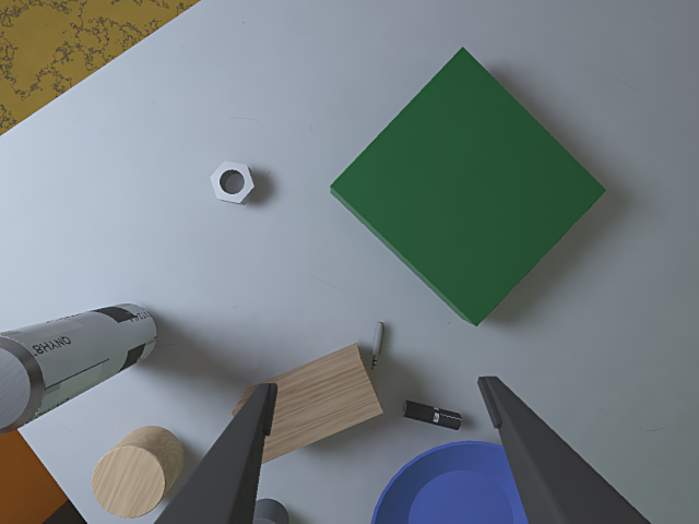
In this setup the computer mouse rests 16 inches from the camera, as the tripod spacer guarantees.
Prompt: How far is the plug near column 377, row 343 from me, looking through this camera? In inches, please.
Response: 12.9 inches.

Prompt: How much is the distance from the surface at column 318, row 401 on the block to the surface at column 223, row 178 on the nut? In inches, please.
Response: 7.8 inches.

